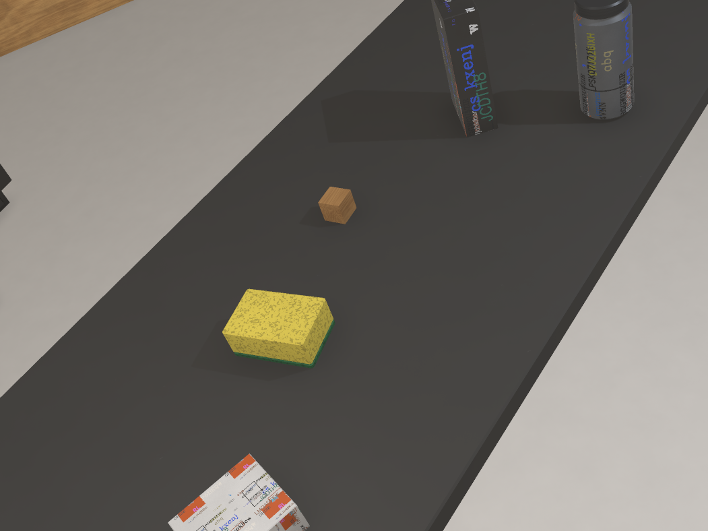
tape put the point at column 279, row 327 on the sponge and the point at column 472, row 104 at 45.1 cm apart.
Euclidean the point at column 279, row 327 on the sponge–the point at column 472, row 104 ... 45.1 cm
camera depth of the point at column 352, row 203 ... 115 cm
